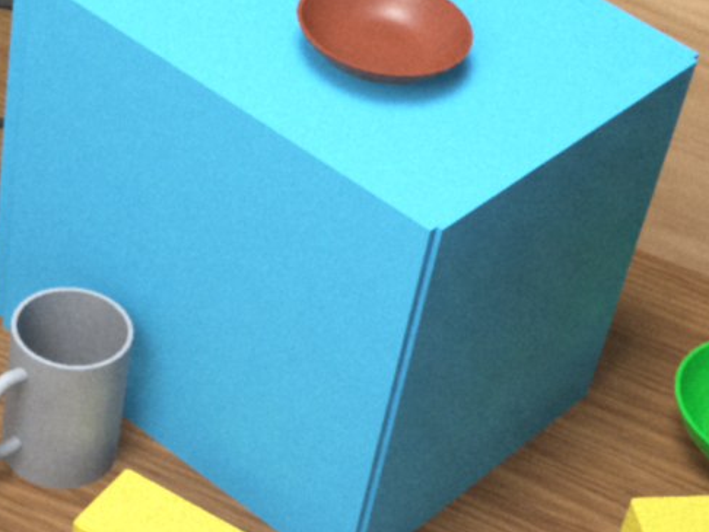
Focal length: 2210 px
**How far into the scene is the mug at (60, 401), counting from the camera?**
Estimated at 1.36 m.

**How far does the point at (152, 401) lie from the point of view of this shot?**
1.44 m.

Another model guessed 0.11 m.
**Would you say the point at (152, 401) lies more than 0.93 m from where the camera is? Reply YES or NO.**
YES

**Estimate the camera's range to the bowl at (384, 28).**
1.35 m.

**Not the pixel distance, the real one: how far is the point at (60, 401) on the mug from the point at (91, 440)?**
I'd say 0.04 m.

